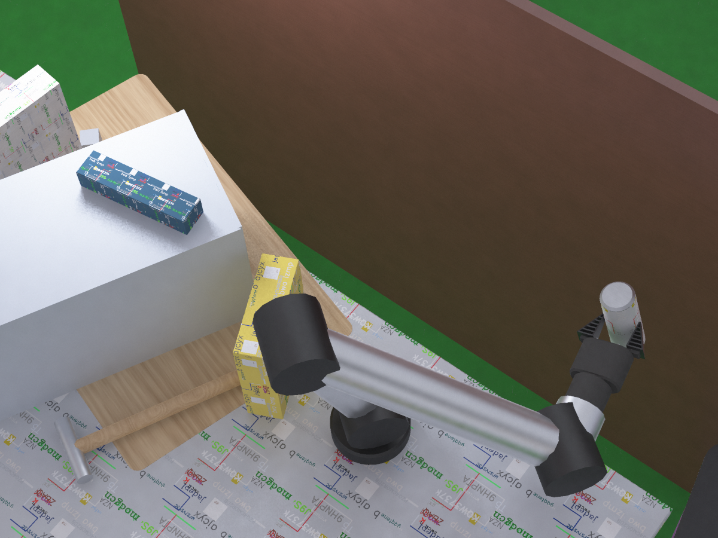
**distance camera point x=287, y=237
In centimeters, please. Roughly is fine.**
Approximately 325 cm

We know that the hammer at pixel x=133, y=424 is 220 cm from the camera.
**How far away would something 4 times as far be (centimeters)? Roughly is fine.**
880 cm

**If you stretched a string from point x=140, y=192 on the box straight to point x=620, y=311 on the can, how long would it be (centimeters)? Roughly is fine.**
Approximately 74 cm

